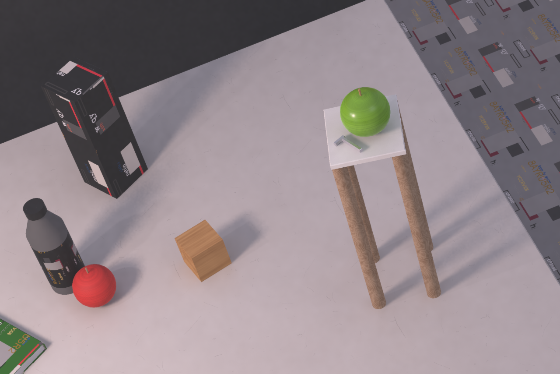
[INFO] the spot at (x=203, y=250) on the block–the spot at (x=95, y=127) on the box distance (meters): 0.25
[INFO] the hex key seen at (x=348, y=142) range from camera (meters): 1.99
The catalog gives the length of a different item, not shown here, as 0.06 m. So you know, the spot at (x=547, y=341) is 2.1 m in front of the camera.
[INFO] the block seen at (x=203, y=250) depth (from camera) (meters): 2.28
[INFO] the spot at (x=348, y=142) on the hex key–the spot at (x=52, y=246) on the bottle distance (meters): 0.5
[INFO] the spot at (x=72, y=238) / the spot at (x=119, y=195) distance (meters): 0.1
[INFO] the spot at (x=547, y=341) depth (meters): 2.1
